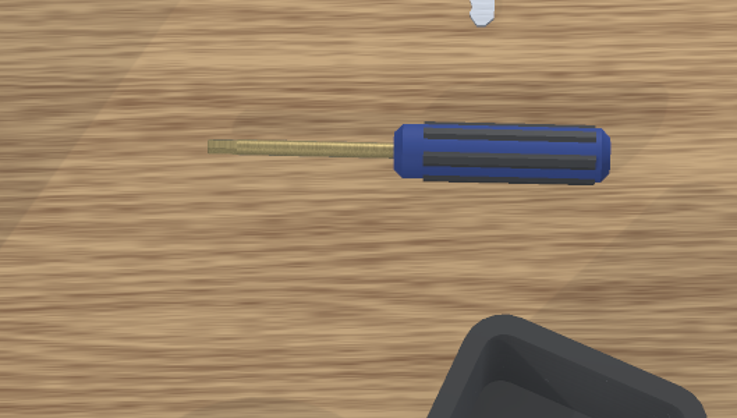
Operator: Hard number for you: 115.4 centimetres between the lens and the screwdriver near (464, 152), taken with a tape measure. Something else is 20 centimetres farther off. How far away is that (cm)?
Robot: 135.4
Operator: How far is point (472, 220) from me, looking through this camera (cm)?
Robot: 116.5
